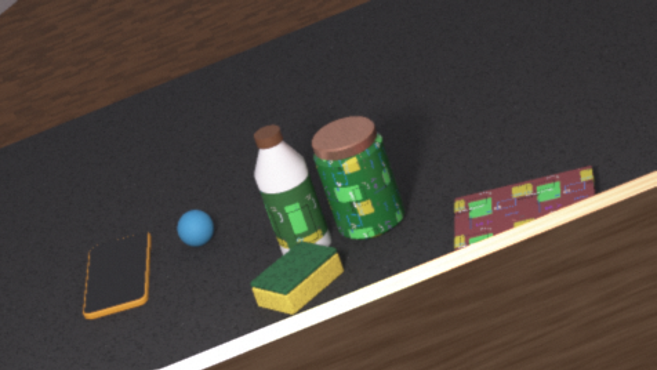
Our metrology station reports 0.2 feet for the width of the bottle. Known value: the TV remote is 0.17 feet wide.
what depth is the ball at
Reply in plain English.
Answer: 9.3 feet from the camera.
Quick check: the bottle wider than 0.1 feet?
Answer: Yes.
